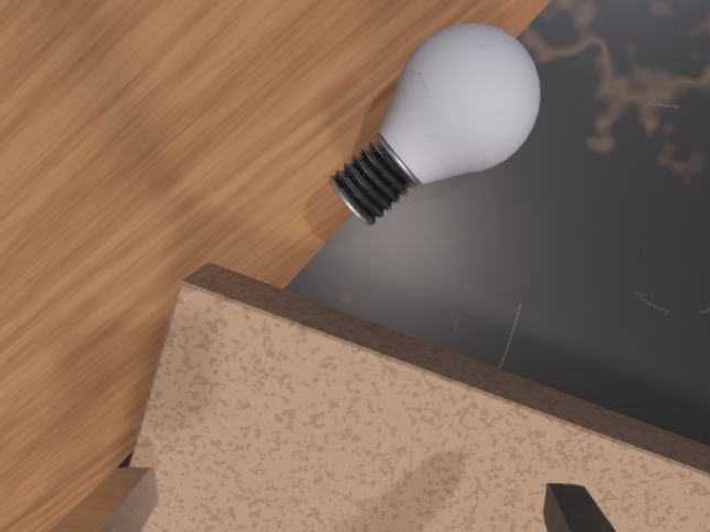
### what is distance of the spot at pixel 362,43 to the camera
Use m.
0.134 m

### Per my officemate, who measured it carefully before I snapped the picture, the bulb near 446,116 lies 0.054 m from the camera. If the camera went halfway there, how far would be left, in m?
0.027 m

